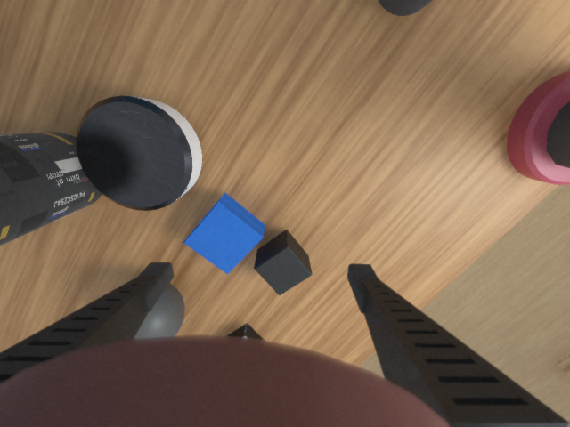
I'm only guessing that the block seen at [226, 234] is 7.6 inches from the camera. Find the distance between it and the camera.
8.5 inches
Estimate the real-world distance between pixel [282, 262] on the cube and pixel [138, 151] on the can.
5.5 inches
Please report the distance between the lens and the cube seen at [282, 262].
8.7 inches
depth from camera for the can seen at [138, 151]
7.4 inches
